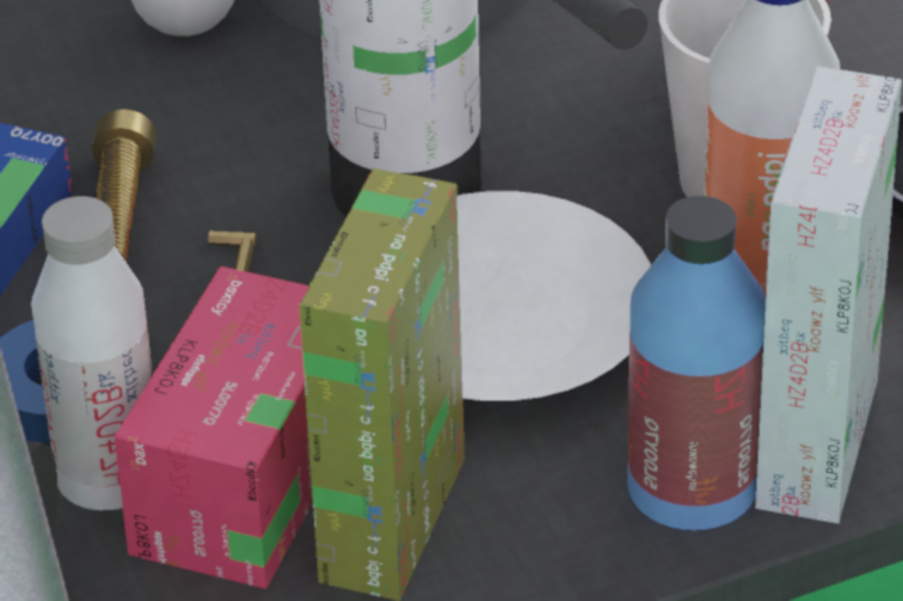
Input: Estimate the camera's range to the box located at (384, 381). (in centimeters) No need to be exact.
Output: 137 centimeters.
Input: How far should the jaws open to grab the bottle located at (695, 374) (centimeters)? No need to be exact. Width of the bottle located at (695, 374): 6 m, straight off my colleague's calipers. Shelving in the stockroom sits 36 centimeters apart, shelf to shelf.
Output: It looks closer to 6 centimeters, so I'd double-check that 6 m.
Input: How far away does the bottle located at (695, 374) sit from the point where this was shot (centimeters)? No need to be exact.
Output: 143 centimeters.
